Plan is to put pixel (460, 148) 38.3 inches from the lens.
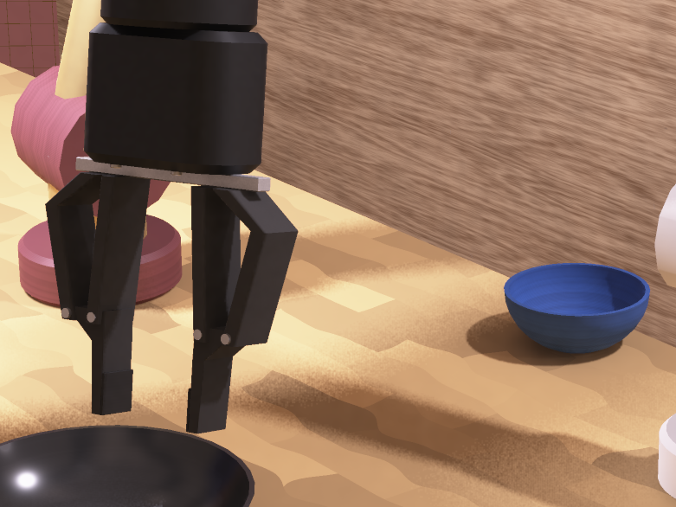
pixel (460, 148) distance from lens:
95.3 inches
